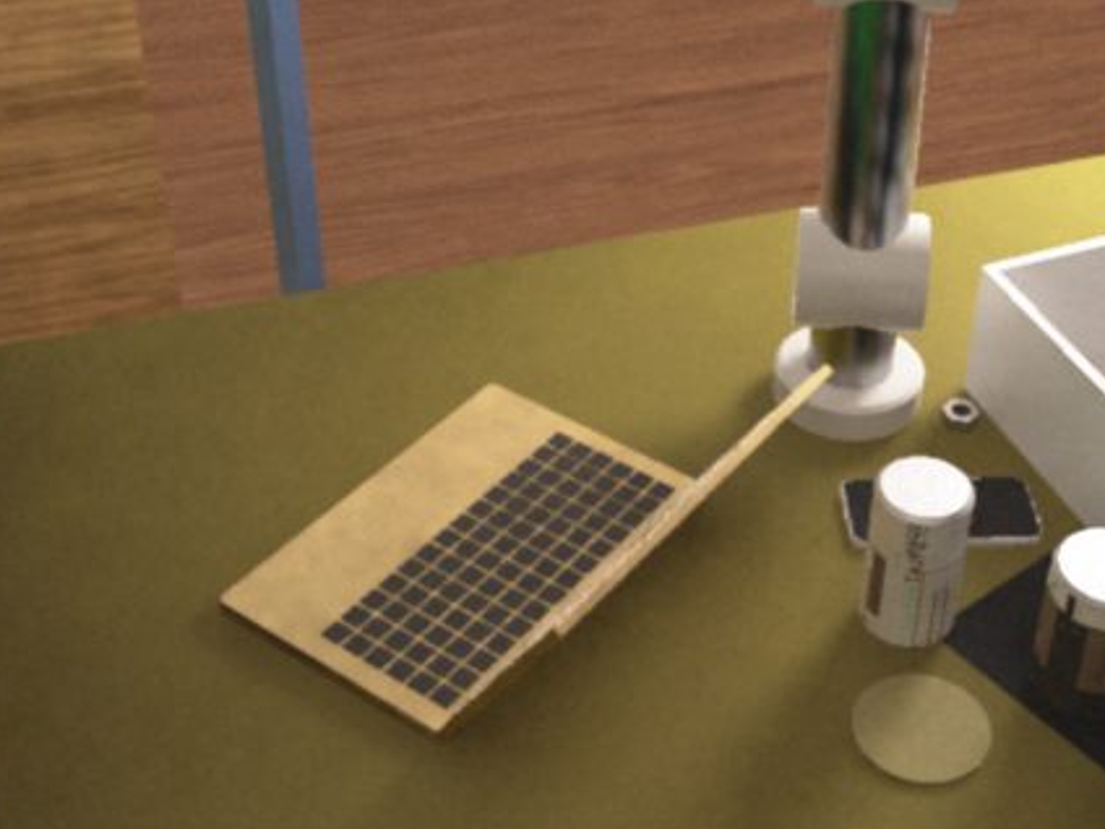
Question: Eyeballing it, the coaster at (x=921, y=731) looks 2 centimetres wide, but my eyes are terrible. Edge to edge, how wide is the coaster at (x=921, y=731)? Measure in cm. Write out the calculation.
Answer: Distance ≈ 117.8 cm
Opposite edges: (853, 731), (989, 731)
Size in the image = 989 - 853 = 136 px
Focal length ≈ 1810 px
True size = distance * size in the image / focal length = 117.8 * 136 / 1810 = 8.9 cm
